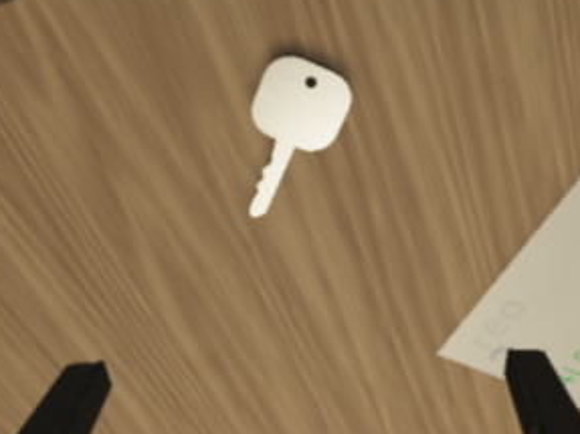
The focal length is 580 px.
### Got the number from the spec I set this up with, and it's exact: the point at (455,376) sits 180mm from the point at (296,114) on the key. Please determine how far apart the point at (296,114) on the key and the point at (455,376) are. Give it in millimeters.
It's 180mm, as stated.

